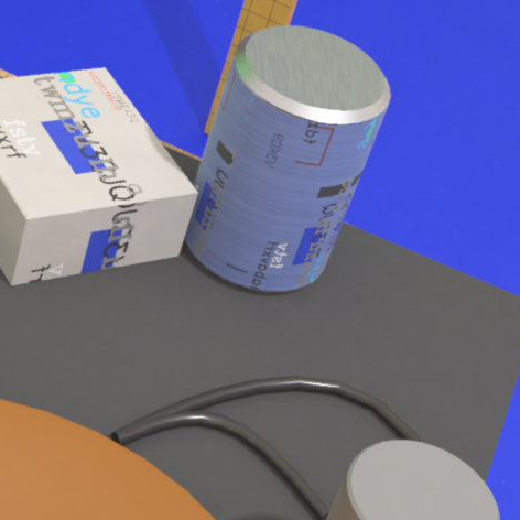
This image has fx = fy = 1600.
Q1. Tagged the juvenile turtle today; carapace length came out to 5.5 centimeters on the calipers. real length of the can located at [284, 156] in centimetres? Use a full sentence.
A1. The span of the can located at [284, 156] along its longest direction is 12.6 centimeters.

